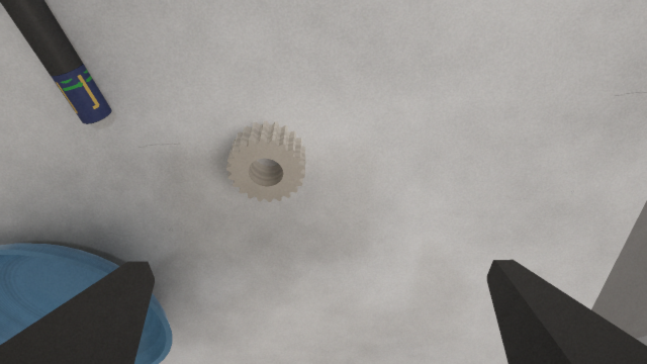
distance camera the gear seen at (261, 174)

15.5 cm

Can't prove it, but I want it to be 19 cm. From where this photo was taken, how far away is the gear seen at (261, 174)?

15.5 cm

